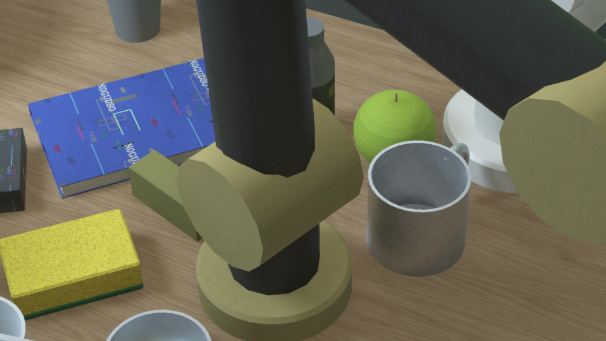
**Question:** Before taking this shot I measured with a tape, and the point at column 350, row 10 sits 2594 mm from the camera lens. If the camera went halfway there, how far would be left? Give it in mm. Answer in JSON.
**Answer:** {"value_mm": 1297}

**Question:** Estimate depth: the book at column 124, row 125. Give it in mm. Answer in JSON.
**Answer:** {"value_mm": 1333}

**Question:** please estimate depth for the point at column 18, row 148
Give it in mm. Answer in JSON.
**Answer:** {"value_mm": 1293}

